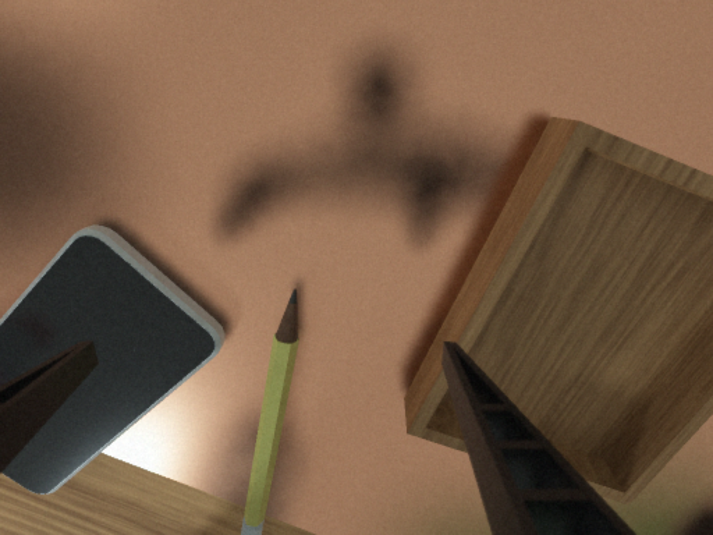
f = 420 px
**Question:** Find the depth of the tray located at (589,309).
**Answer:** 6.3 inches

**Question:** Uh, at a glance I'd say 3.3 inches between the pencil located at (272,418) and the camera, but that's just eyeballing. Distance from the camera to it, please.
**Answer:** 7.1 inches

